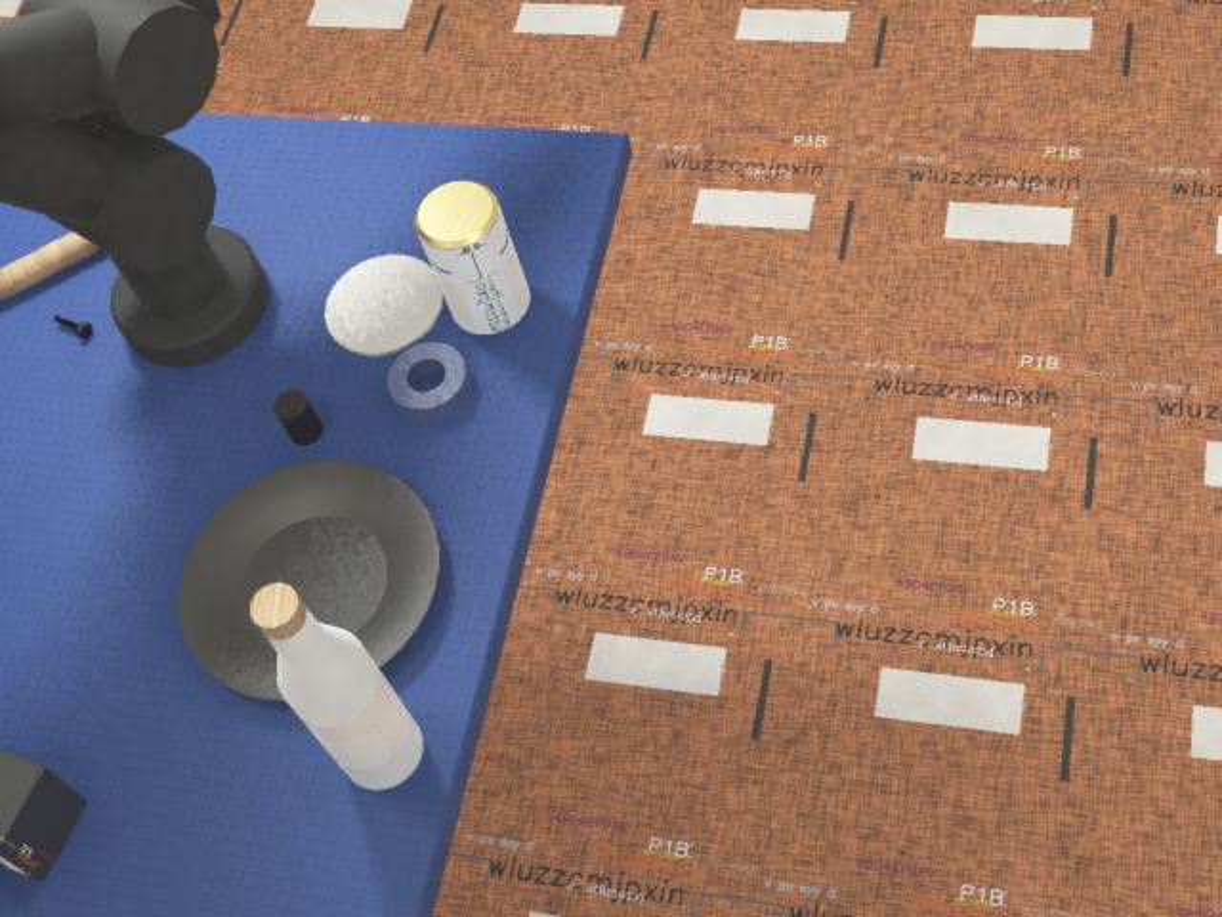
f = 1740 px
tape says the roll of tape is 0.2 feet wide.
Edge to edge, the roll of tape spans 0.2 feet.
